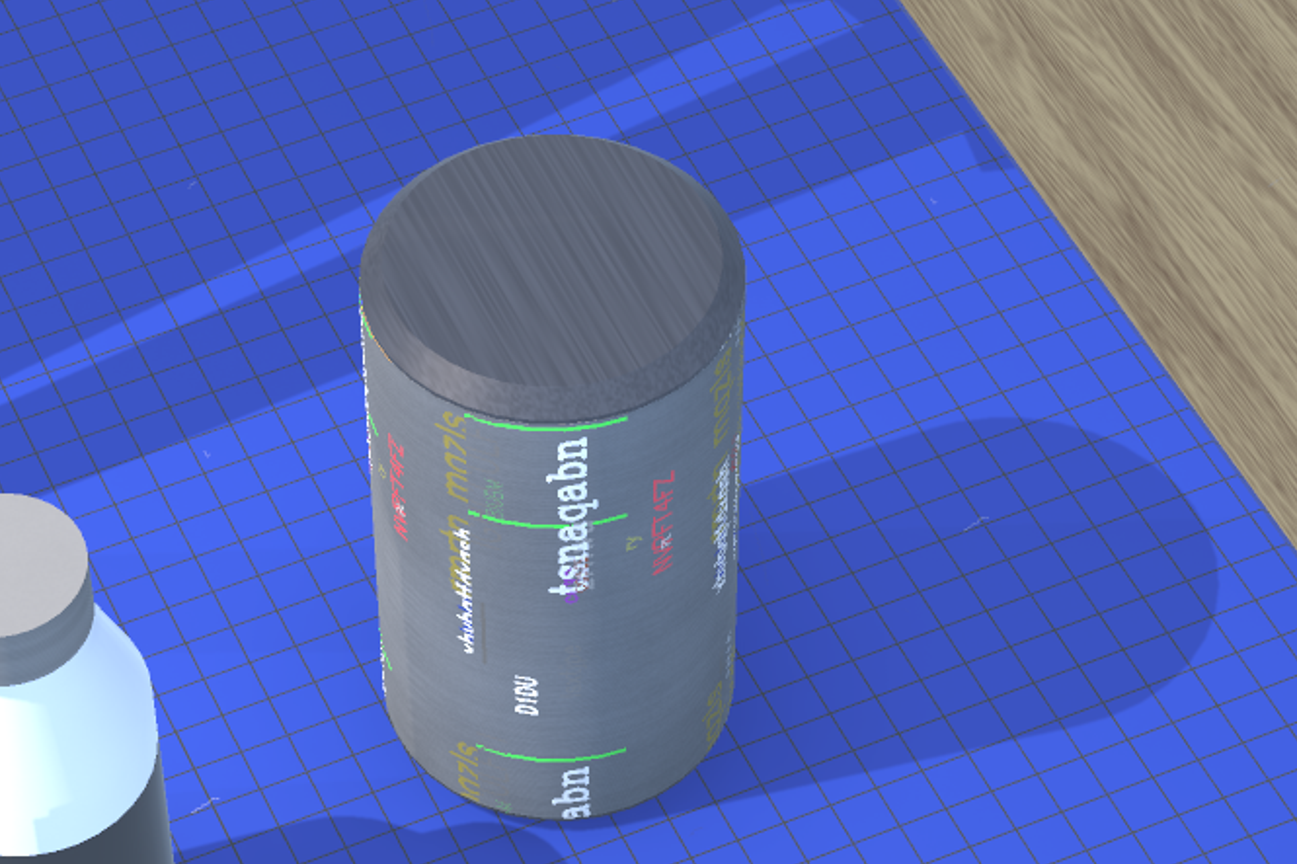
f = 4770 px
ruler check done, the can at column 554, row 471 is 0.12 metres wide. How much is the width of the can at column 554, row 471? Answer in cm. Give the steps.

Real span ≈ 12.0 cm, as given
So the width is 12.0 cm.
